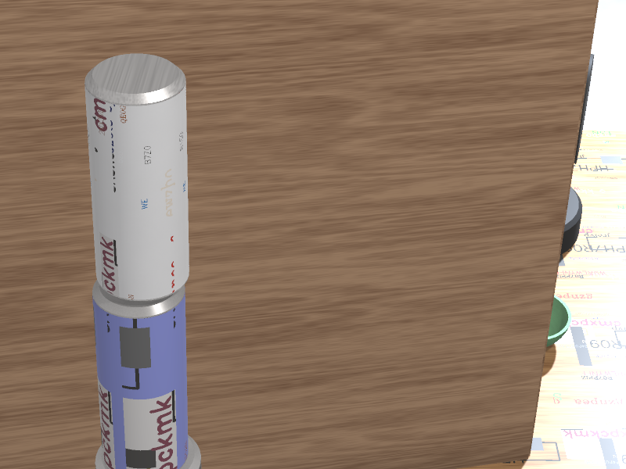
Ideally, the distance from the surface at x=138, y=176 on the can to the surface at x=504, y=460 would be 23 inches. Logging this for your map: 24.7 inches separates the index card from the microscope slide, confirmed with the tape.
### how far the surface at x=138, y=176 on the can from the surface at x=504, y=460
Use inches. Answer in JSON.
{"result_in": 21.3}

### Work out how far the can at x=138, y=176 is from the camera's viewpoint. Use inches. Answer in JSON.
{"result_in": 31.5}

